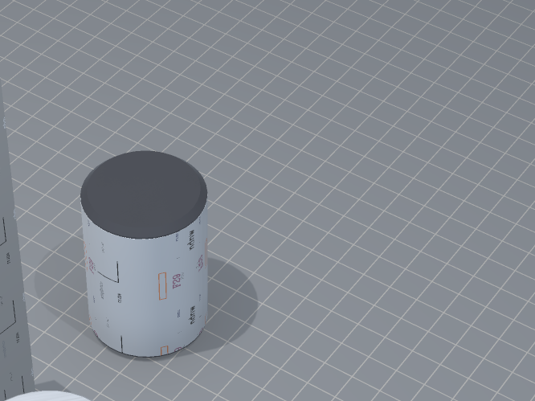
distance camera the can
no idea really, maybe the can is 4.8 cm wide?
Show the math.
Physical size ≈ 7.2 cm
Opposite edges: (84, 253), (207, 253)
Size in the image = 207 - 84 = 123 px
Focal length ≈ 1700 px
Depth = focal length × physical size / size in the image = 1700 × 7.2 / 123 = 99.5 cm
